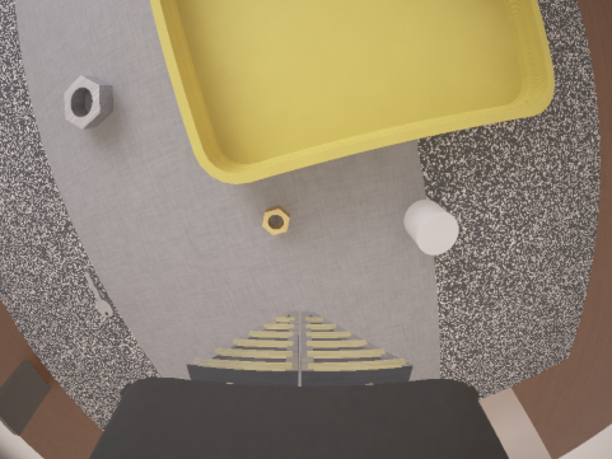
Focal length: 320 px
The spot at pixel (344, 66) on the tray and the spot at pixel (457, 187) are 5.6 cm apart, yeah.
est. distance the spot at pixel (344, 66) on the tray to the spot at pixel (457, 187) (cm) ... 5.6
